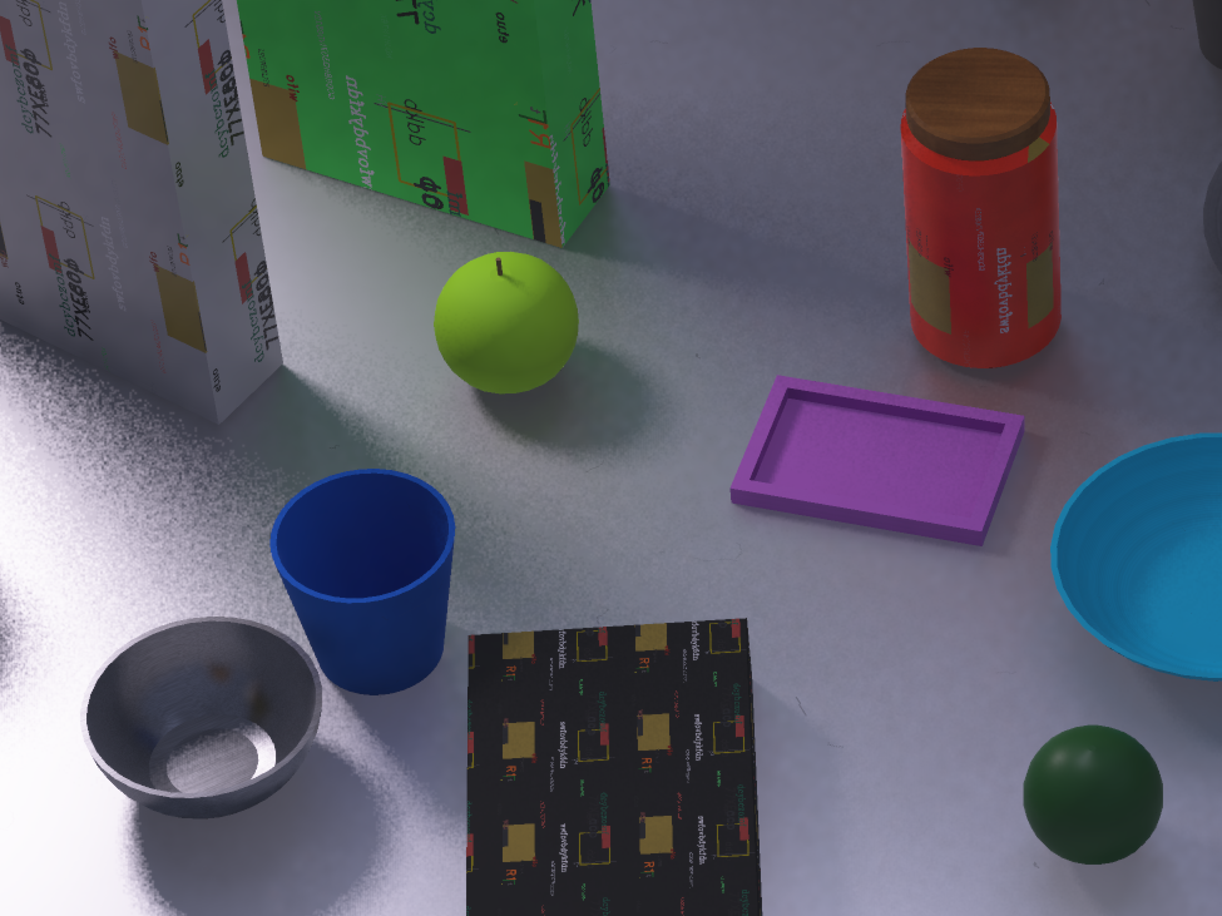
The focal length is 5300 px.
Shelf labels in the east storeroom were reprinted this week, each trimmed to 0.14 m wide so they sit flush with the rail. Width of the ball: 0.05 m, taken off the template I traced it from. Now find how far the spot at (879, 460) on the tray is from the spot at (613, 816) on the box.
0.23 m.

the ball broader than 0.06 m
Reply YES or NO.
NO.

